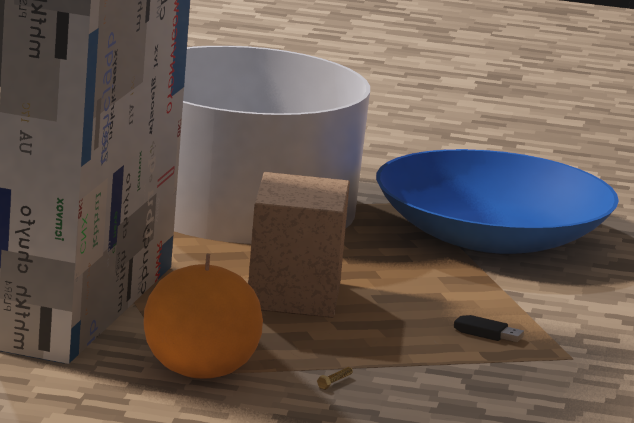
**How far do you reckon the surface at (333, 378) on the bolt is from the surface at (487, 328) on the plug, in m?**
0.14m

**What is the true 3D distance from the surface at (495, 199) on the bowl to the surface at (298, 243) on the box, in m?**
0.29m

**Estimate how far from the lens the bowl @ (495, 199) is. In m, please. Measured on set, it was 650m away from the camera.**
It looks closer to 2.09m, so I'd double-check that 650m.

